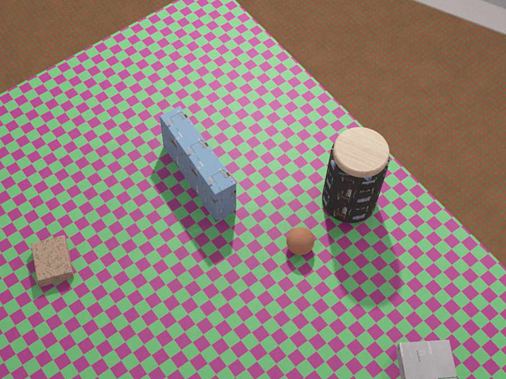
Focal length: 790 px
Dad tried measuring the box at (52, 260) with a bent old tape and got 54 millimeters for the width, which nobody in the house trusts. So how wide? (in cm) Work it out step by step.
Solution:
Depth ≈ 118.4 cm
Edges: (34, 264), (69, 257)
Span in pixels = √((69 - 34)² + (264 - 257)²) = 36 px
Physical span = depth × span in pixels / focal length = 118.4 × 36 / 790 = 5.4 cm
